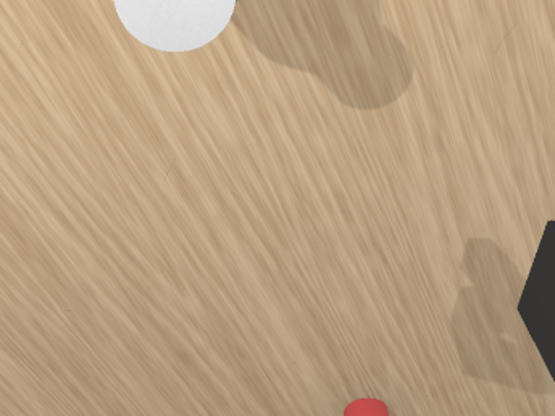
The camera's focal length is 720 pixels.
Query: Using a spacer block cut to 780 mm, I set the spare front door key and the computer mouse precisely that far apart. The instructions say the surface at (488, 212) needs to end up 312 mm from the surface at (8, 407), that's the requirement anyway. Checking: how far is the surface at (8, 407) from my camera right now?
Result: 466 mm, roughly.
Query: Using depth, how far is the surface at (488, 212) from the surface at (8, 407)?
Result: About 321 mm apart.
